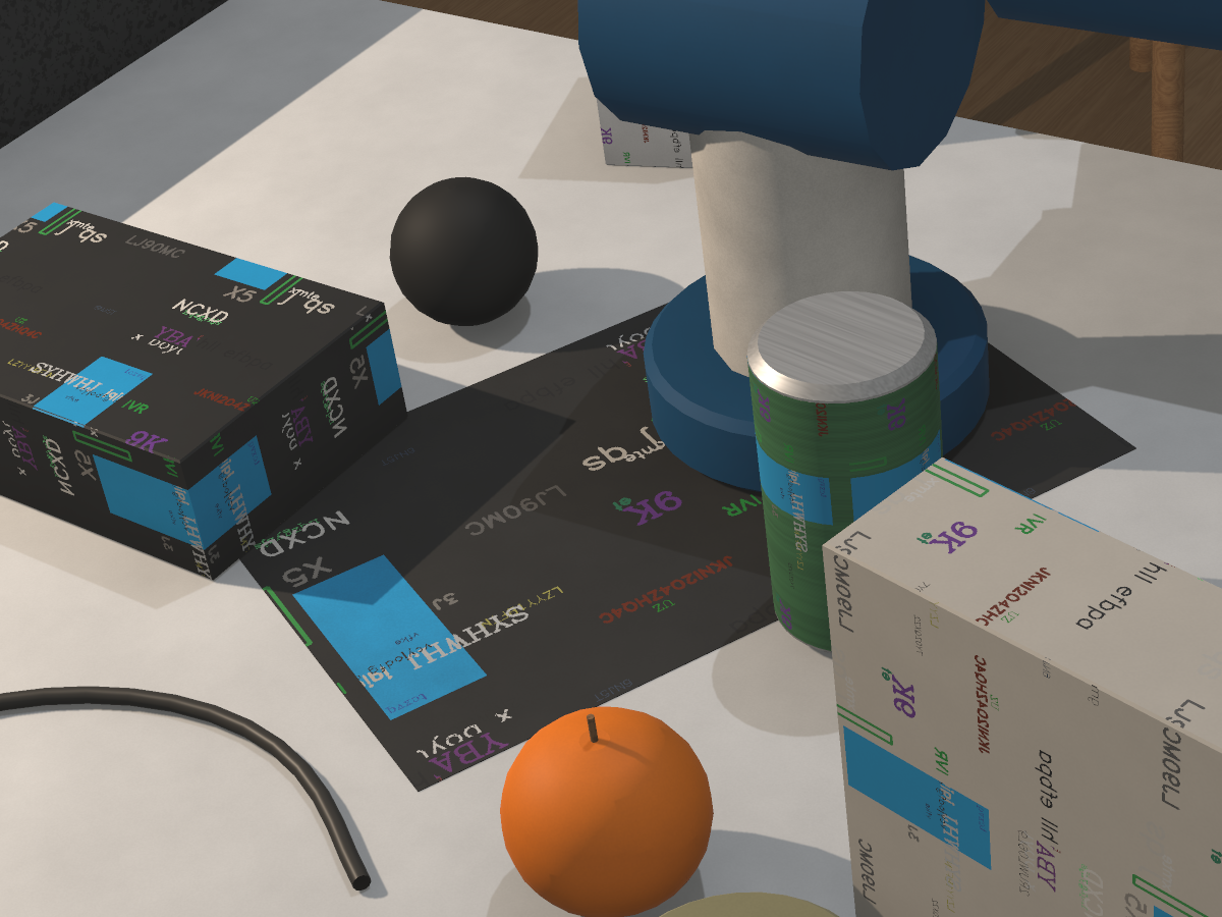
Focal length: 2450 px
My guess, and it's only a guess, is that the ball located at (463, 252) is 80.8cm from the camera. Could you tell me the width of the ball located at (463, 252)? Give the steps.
Depth ≈ 108.7 cm
Endpoints: (390, 251), (537, 251)
Apparent span = 537 - 390 = 147 px
Real span = depth * apparent span / focal length = 108.7 * 147 / 2450 = 6.5 cm
